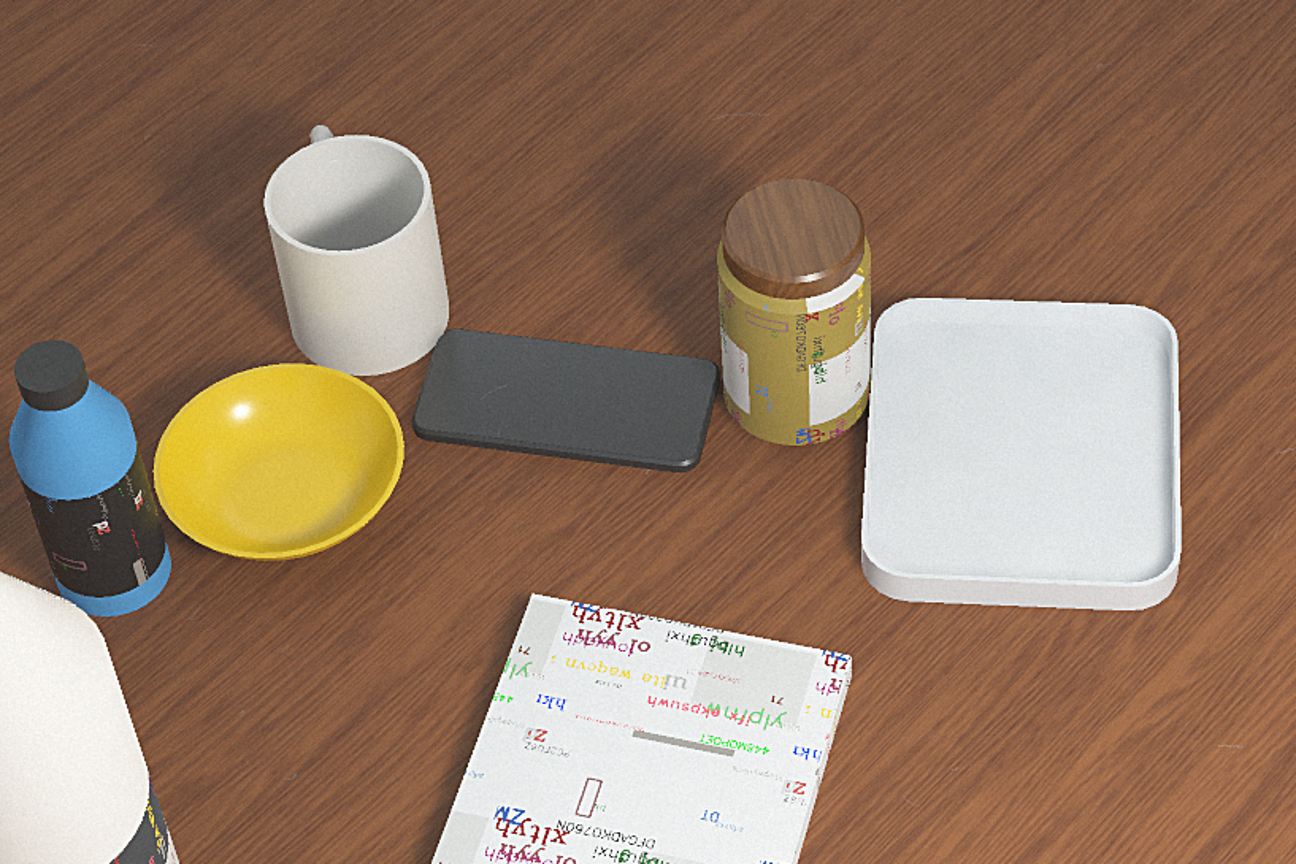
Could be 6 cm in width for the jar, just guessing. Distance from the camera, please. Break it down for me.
Actual size: about 6.9 cm
Endpoints: (720, 312), (870, 312)
Apparent size = 870 - 720 = 150 px
Focal length: about 3040 px
Distance = focal length * actual size / apparent size = 3040 * 6.9 / 150 = 139.8 cm
